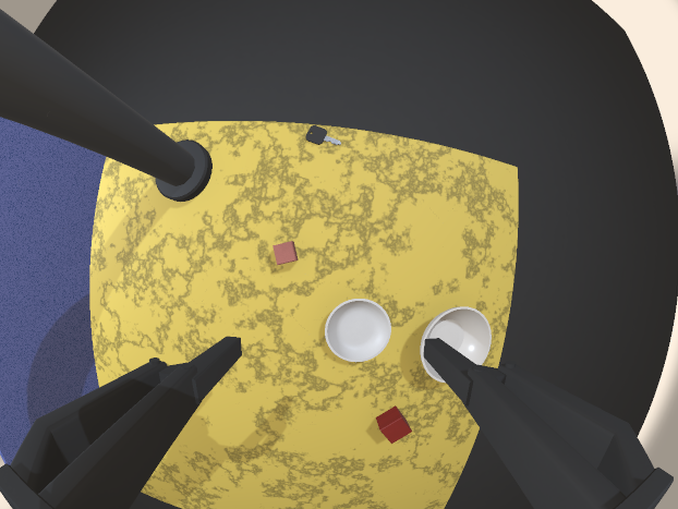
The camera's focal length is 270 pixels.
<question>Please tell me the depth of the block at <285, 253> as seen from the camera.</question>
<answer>13 inches.</answer>
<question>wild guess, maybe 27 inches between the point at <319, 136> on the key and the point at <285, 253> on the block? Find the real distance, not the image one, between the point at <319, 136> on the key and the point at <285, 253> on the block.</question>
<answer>7 inches.</answer>
